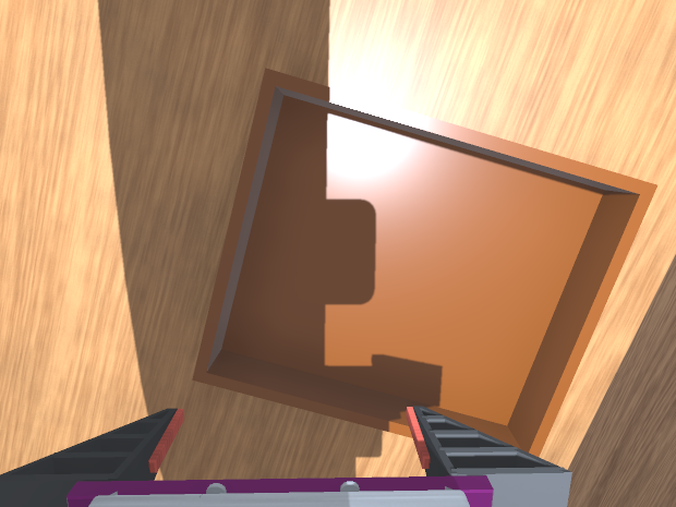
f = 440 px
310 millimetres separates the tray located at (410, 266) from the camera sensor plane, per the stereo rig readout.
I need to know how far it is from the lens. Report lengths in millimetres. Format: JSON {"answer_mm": 310}
